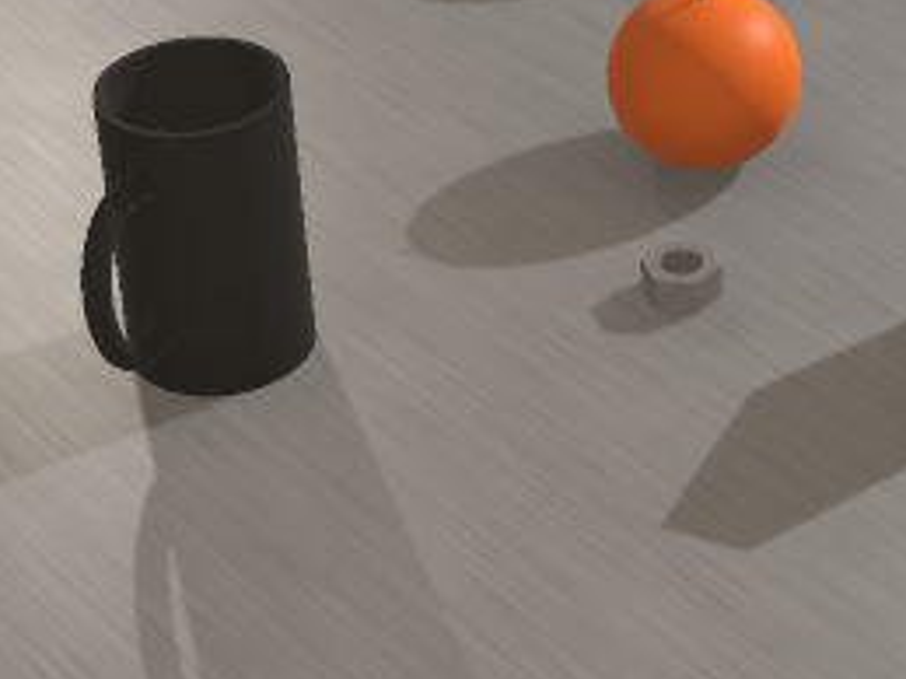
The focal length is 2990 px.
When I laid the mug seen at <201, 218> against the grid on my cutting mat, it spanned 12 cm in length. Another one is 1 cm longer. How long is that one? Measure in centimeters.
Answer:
13 cm
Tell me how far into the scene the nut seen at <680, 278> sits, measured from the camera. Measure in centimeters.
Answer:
~104.1 cm
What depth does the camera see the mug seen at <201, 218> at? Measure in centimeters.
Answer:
~97.2 cm
